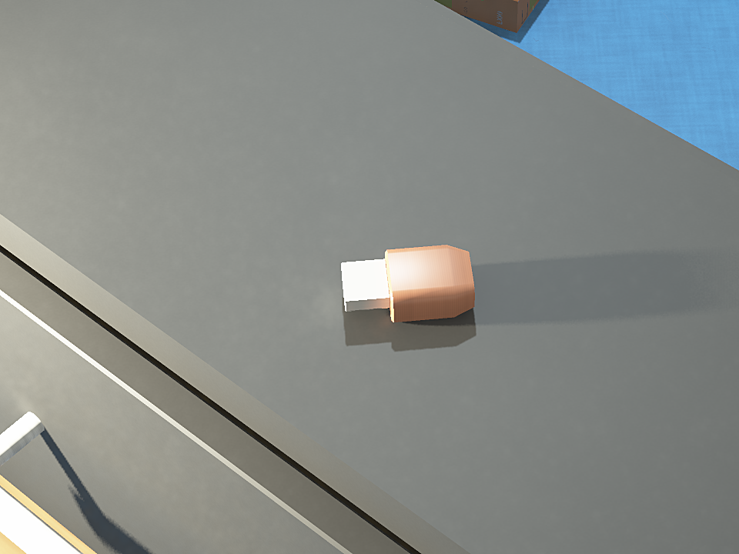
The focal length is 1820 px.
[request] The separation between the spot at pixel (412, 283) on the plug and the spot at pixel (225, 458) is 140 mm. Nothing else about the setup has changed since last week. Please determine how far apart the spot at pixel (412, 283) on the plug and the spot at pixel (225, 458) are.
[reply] The spot at pixel (412, 283) on the plug and the spot at pixel (225, 458) are 140 mm apart.
